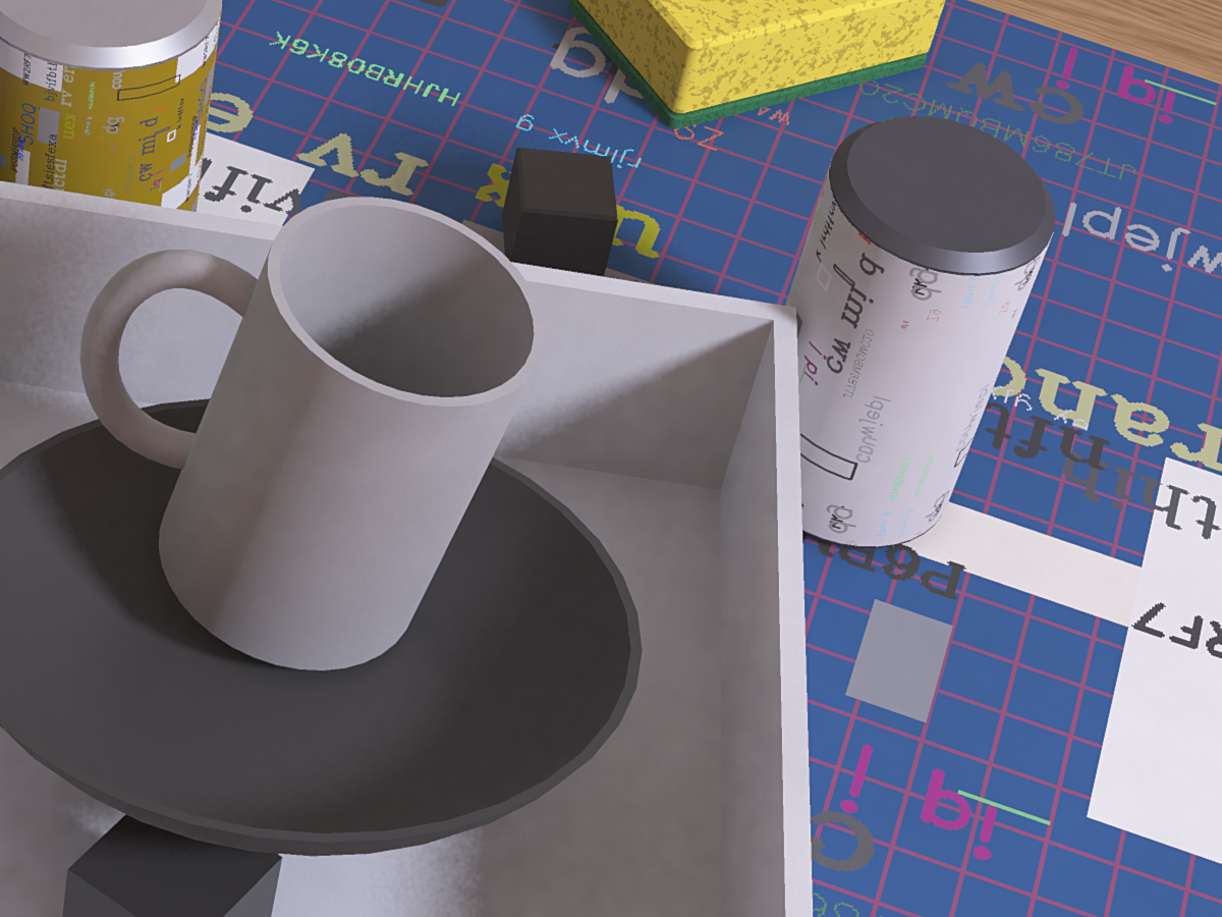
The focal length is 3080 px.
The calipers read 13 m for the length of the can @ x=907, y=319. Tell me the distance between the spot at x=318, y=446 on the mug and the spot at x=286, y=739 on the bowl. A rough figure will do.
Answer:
~9 centimeters.
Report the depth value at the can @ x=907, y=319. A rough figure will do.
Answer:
~87 centimeters.
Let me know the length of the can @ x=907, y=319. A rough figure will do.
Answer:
Roughly 13 centimeters. The 13 m figure must have the wrong number or unit.
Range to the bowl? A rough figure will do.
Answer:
~79 centimeters.
